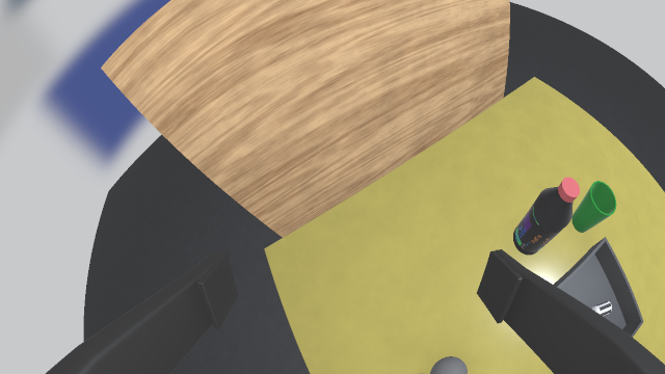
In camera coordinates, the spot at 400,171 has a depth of 50 centimetres.
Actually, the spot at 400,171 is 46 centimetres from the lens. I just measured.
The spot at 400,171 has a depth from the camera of 46 centimetres.
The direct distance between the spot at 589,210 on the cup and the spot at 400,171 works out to 37 centimetres.
